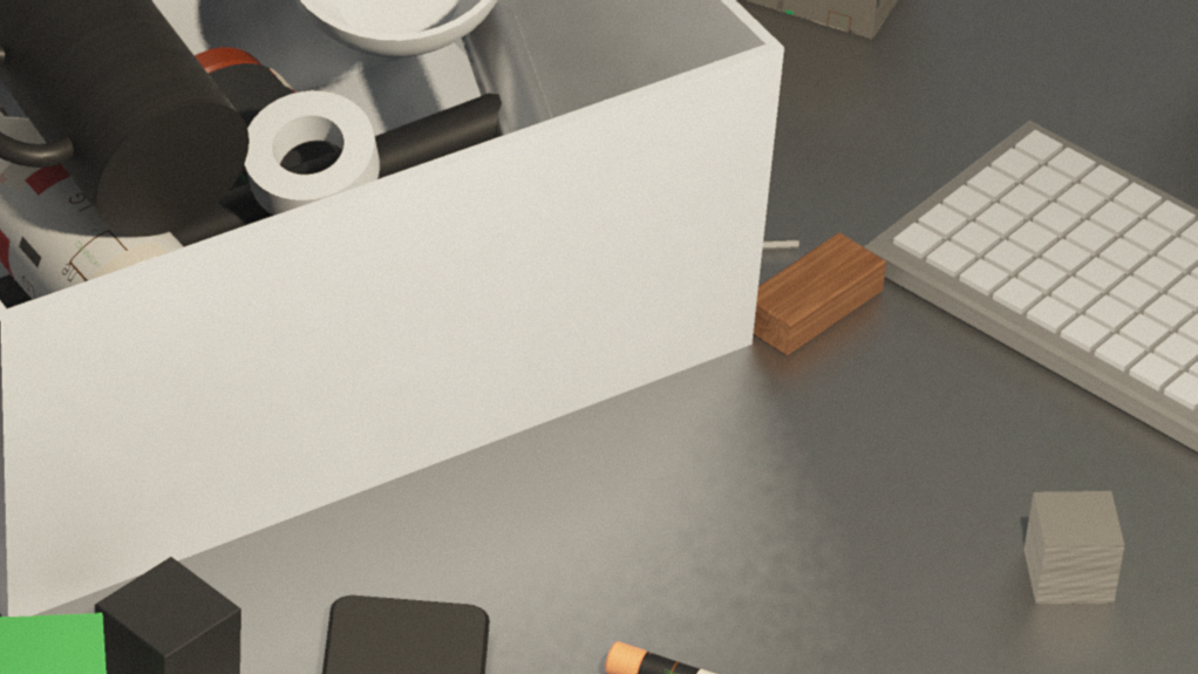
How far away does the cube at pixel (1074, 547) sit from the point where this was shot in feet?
About 7 ft from the camera.

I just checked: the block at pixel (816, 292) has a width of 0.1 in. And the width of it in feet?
It looks closer to 0.1 ft, so I'd double-check that 0.1 in.

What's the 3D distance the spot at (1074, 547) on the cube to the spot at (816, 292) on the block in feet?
Approximately 0.7 ft.

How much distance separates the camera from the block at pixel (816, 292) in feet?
7.4 ft, roughly.

